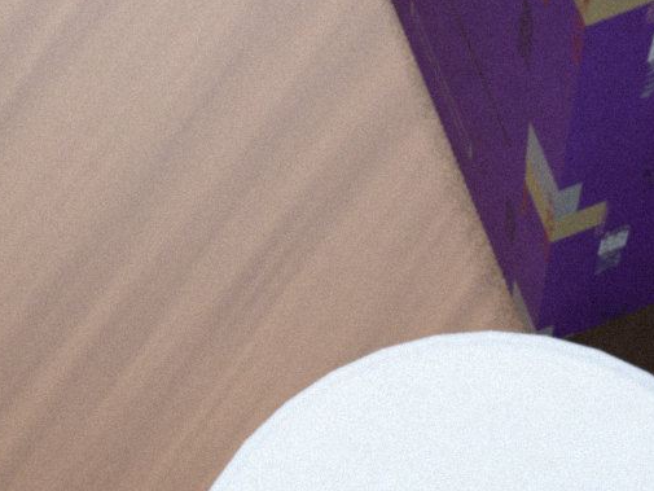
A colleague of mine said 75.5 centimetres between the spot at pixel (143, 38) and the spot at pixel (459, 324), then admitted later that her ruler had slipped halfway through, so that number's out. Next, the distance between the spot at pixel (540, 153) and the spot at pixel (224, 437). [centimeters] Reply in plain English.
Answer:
About 10.8 centimetres, straight-line.
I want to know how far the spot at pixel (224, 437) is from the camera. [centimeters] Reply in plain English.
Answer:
The camera is 34.3 centimetres from the spot at pixel (224, 437).
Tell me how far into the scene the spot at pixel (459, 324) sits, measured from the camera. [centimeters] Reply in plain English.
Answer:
34.5 centimetres, roughly.
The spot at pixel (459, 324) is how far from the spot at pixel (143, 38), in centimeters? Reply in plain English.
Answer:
Somewhere around 7.3 centimetres.
